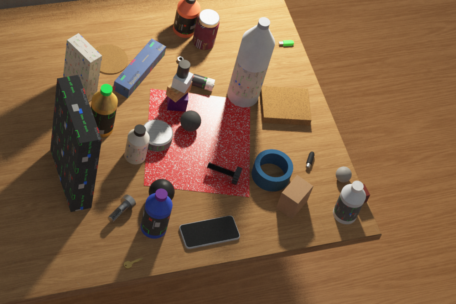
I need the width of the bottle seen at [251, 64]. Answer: 0.09 metres
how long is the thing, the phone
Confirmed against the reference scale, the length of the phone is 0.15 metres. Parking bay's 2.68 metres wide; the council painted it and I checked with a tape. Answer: 0.15 metres
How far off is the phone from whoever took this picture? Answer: 3.27 metres
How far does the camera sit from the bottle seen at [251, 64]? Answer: 3.38 metres
